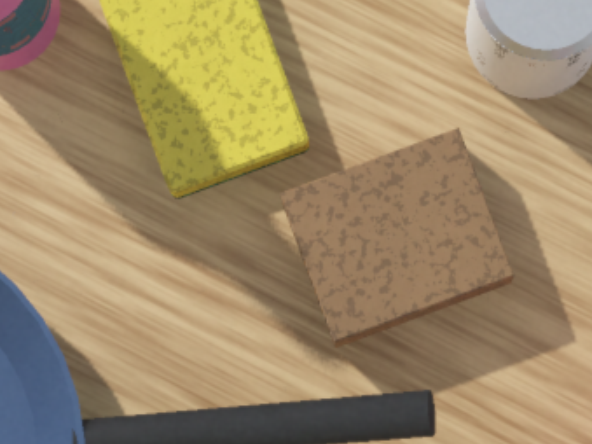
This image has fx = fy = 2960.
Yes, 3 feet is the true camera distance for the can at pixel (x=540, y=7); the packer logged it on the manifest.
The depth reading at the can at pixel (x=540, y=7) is 3 feet.
